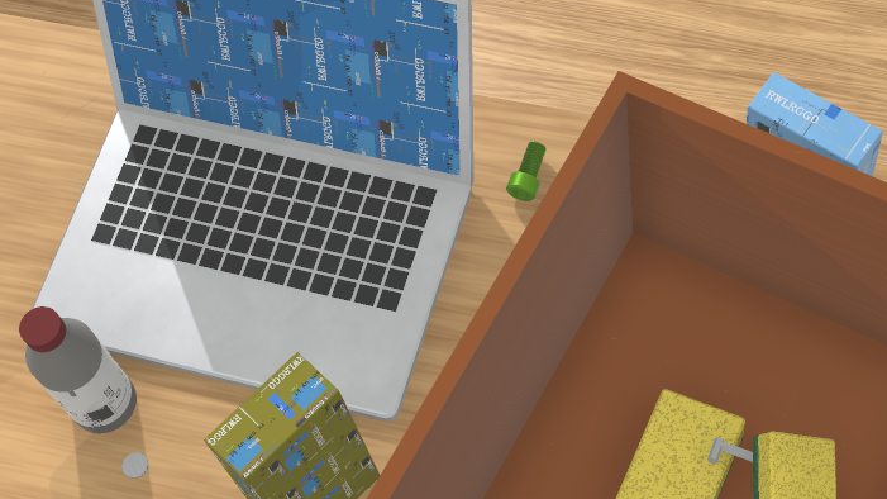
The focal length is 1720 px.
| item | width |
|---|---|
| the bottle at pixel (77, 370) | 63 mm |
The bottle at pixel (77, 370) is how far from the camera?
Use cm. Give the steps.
True span ≈ 6.3 cm (your figure)
Endpoints: (48, 392), (101, 345)
Span in the image = sqrt((101 - 48)^2 + (392 - 345)^2) = 71 px
Distance from the camera = focal length * true span / span in the image = 1720 * 6.3 / 71 = 152.6 cm
